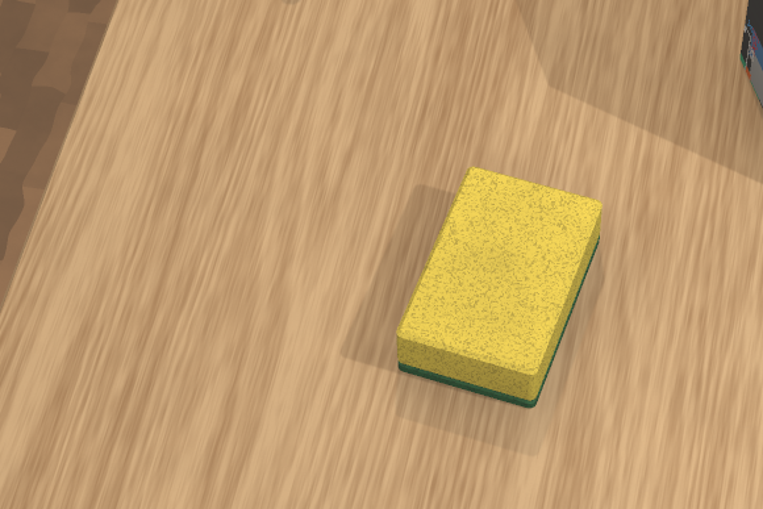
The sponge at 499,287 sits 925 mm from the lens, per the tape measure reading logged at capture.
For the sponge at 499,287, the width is 63 mm.
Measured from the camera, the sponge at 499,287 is 925 mm away.
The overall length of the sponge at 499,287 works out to 96 mm.
